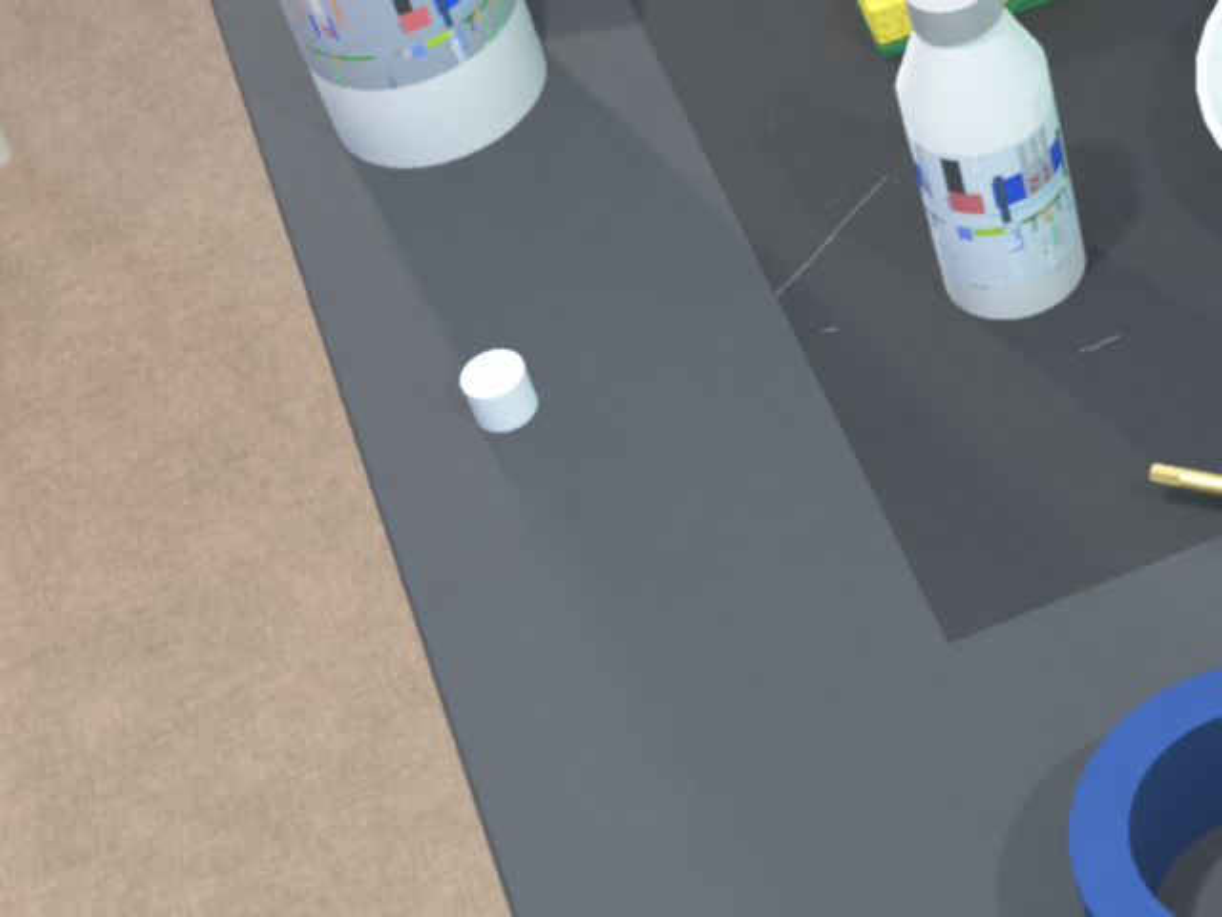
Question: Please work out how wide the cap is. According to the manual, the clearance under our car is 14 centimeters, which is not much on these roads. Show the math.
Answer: Depth ≈ 98.6 cm
Opposite edges: (469, 404), (529, 378)
Span in pixels = sqrt((529 - 469)^2 + (404 - 378)^2) = 65 px
Focal length ≈ 2850 px
True span = depth * span in pixels / focal length = 98.6 * 65 / 2850 = 2.2 cm
